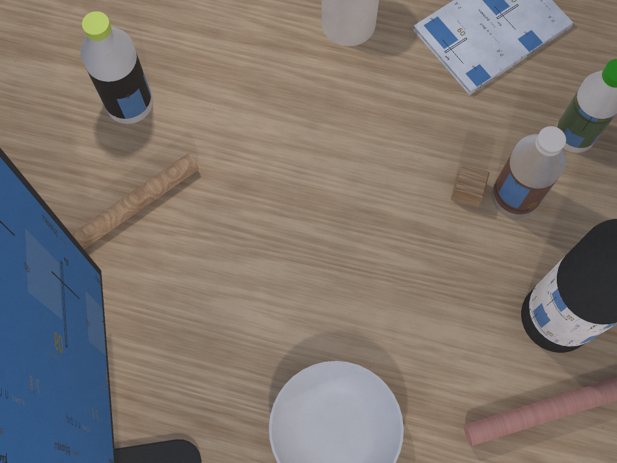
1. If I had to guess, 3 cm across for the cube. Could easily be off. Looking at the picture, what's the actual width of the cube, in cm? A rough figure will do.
~4 cm
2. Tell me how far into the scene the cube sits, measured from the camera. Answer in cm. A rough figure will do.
~105 cm
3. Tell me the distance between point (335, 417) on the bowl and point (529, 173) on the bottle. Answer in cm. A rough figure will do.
~36 cm
